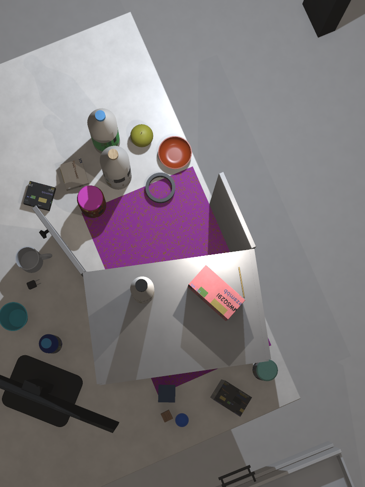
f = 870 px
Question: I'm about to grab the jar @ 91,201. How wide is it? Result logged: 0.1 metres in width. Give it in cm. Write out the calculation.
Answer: True span ≈ 10.0 cm (as stated)
Answer: 10.0 cm
